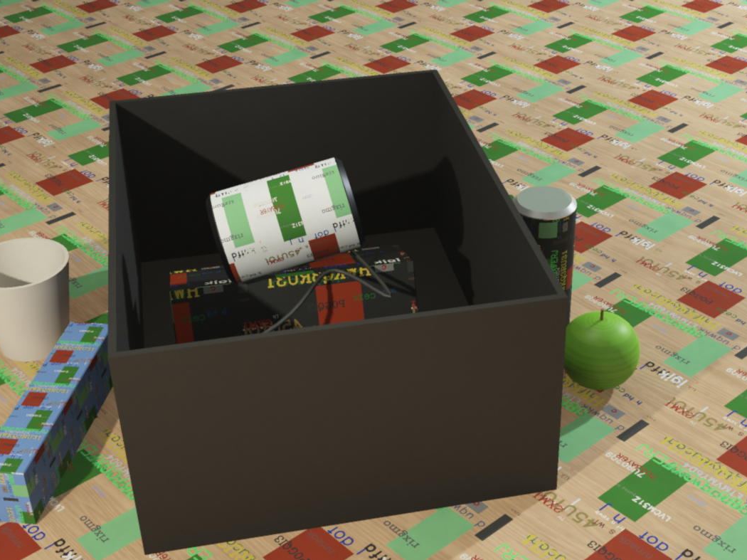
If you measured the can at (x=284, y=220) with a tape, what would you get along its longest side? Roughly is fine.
approx. 4 inches
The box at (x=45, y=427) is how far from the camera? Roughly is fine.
approx. 35 inches
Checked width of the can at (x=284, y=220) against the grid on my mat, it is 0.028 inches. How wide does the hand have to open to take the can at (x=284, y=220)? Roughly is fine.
About 3 inches, going by the photo. Is 0.028 inches a typo?
